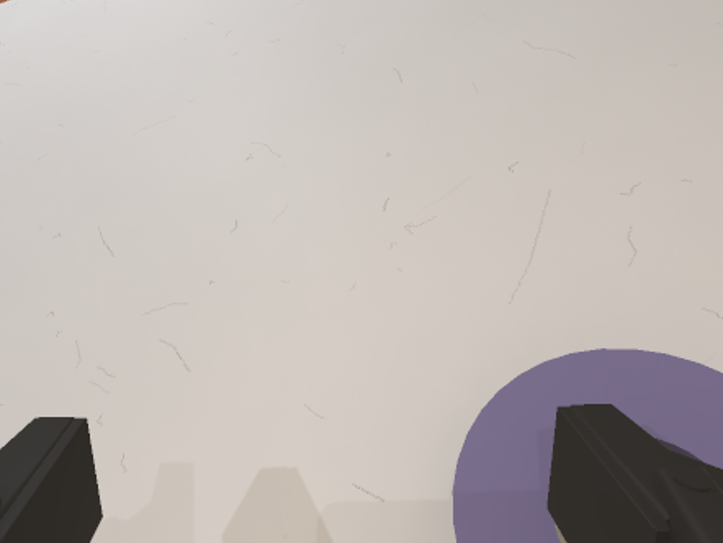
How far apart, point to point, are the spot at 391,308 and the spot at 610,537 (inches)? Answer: 3.5 in.
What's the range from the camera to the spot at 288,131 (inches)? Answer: 8.5 in.
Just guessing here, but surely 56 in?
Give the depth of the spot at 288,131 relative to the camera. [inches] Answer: 8.5 in.
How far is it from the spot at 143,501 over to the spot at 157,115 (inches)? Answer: 6.3 in.
